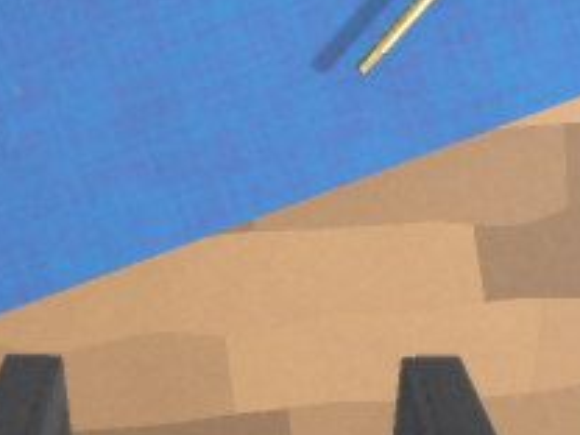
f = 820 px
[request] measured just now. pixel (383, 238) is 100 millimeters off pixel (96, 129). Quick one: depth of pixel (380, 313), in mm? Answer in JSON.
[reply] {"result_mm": 279}
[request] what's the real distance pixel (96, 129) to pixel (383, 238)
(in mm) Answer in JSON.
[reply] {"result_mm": 100}
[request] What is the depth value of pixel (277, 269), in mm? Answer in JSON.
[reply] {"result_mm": 272}
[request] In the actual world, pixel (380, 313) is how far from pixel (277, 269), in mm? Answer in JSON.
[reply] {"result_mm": 37}
